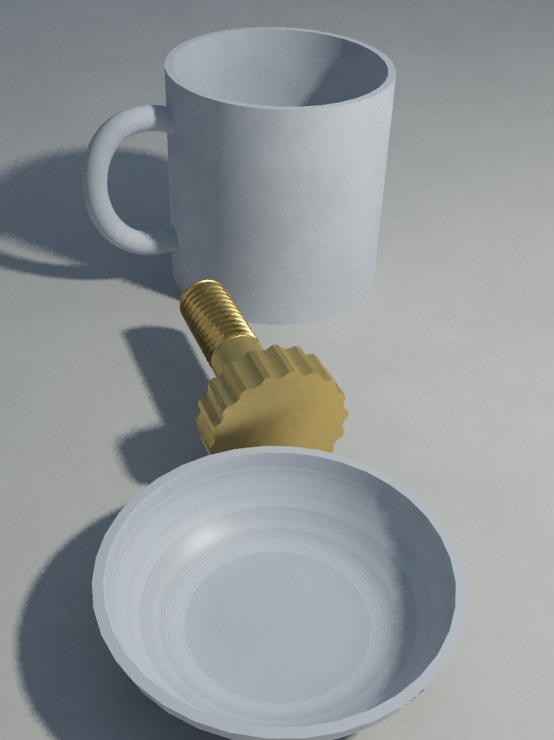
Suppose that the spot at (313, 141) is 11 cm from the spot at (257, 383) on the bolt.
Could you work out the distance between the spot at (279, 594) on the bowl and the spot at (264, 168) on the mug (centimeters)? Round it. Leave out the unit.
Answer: 16
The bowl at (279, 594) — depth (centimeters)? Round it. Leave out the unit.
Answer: 29
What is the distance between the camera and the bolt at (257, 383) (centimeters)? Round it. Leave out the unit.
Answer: 31
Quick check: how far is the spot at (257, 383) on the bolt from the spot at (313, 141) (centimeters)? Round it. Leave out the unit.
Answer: 11
